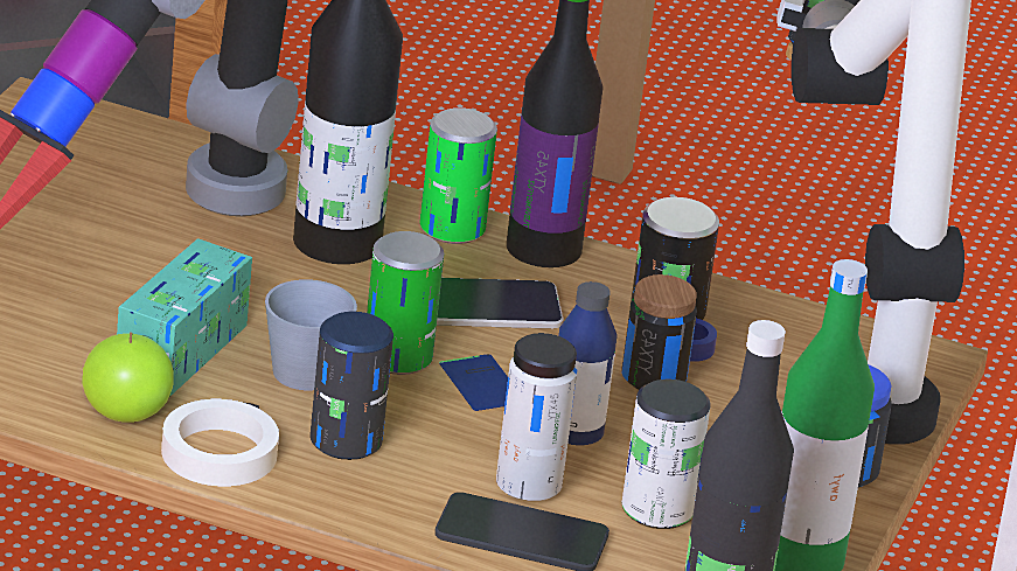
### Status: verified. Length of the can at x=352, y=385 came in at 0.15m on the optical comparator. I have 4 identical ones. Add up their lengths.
0.6m

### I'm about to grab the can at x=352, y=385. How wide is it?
0.07m

